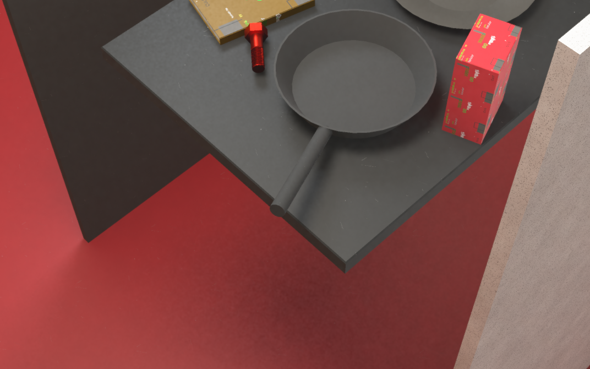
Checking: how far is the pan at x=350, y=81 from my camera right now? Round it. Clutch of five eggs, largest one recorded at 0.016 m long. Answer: 1.5 m.
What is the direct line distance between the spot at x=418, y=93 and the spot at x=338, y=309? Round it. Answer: 0.9 m.
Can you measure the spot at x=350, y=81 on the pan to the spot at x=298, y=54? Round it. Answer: 0.1 m.
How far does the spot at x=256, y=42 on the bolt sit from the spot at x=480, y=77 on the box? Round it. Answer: 0.4 m.
